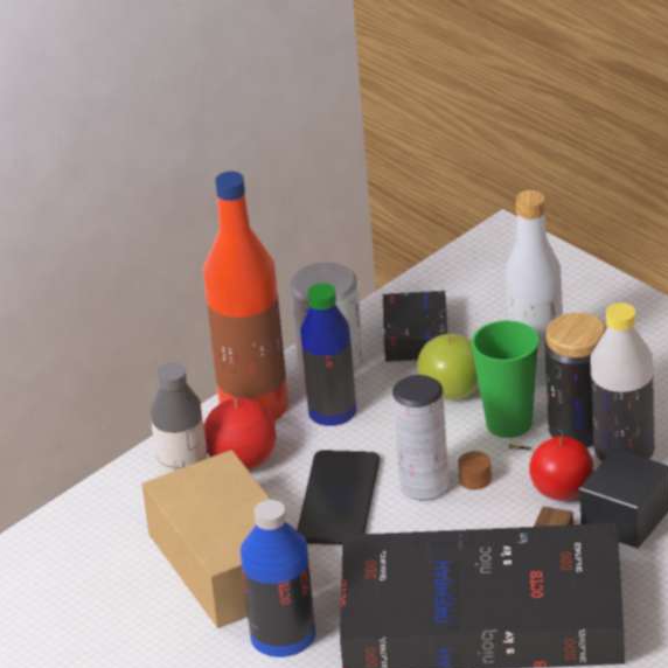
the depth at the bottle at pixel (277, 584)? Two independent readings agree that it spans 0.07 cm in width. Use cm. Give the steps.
0.07 cm can't be right, so I'll go by the picture.
True size ≈ 6.7 cm
Edge pixels: (243, 582), (310, 575)
Apparent size = sqrt((310 - 243)^2 + (582 - 575)^2) = 67 px
Focal length ≈ 3730 px
Distance from the camera = focal length * true size / apparent size = 3730 * 6.7 / 67 = 373.0 cm
